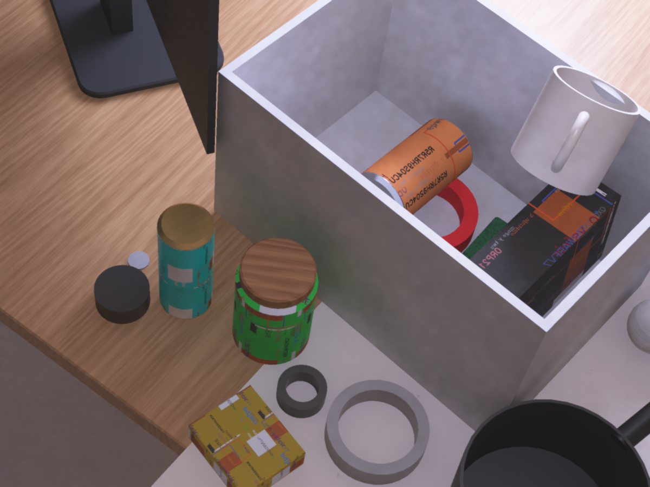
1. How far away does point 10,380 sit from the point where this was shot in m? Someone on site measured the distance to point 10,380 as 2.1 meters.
2.1
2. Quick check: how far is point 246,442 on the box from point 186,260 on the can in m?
0.18
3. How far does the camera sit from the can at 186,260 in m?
1.141
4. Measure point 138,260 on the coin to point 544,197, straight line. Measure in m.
0.421
